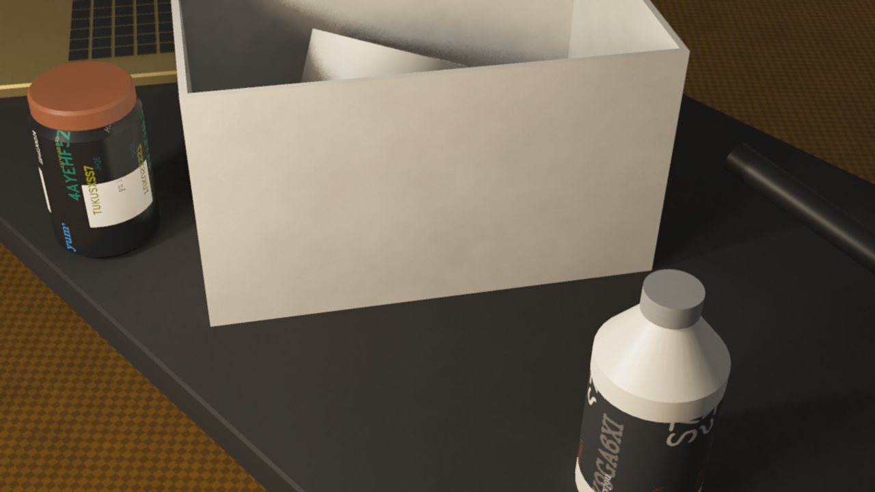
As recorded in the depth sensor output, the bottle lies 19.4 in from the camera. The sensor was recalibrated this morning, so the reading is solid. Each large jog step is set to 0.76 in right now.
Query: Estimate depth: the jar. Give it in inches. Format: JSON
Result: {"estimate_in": 25.4}
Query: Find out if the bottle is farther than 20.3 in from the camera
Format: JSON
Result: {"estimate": false}
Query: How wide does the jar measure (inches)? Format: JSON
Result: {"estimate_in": 2.4}
